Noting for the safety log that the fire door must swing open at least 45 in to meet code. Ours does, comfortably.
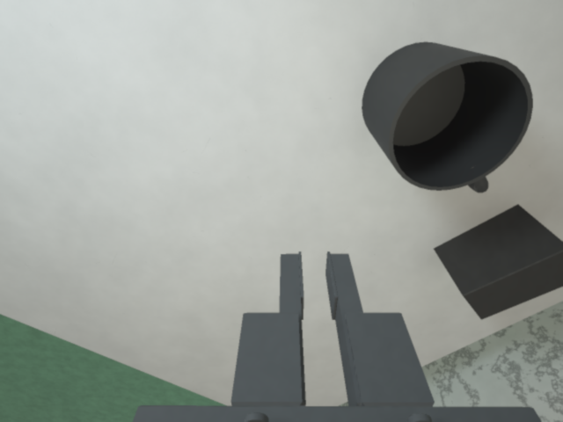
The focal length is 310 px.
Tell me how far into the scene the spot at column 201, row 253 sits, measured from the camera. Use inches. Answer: 15 in
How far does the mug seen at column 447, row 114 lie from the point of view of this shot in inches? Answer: 11 in
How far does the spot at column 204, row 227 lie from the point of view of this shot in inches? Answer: 14.1 in
